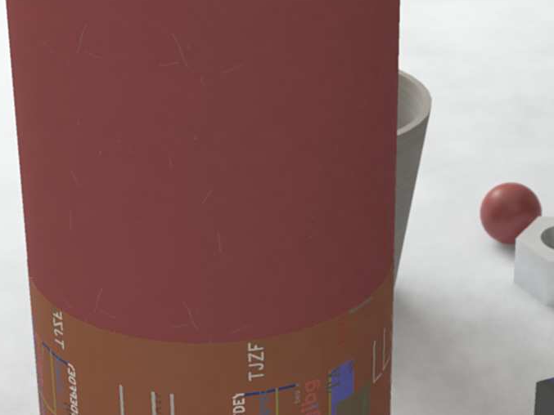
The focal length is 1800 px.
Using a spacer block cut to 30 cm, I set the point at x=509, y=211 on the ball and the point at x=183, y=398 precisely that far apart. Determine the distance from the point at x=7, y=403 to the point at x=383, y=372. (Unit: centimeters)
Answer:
21.2 cm
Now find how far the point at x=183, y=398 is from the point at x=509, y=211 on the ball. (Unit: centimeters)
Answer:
30 cm
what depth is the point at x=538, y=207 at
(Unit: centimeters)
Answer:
61.7 cm
